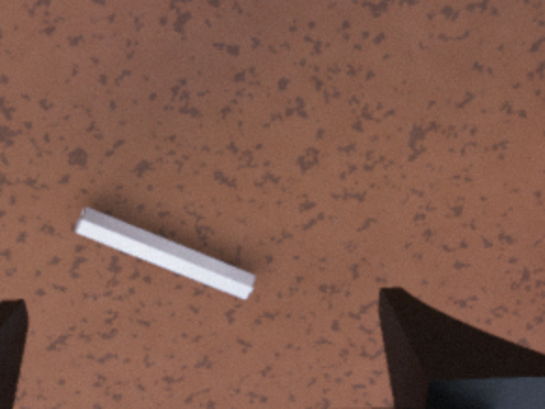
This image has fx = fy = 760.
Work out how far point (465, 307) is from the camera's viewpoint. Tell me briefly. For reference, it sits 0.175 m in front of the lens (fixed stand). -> 0.175 m.
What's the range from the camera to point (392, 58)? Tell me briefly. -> 0.145 m from the camera.
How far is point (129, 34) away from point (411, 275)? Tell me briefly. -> 0.079 m
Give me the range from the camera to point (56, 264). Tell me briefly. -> It's 0.16 m away.
